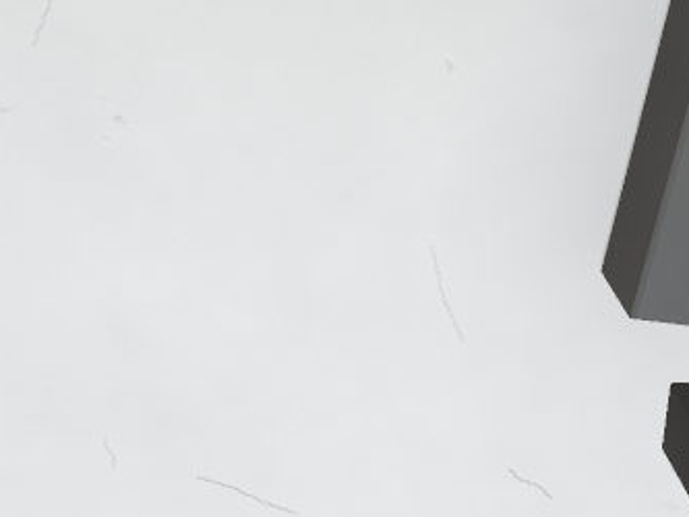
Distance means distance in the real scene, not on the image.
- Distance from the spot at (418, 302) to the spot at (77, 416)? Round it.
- 9 centimeters
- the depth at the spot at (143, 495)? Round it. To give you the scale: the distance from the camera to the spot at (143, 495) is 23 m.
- Roughly 23 centimeters. The 23 m figure must have the wrong number or unit.
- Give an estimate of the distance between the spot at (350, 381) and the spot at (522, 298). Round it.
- 4 centimeters
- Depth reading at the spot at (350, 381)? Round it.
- 22 centimeters
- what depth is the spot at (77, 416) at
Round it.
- 22 centimeters
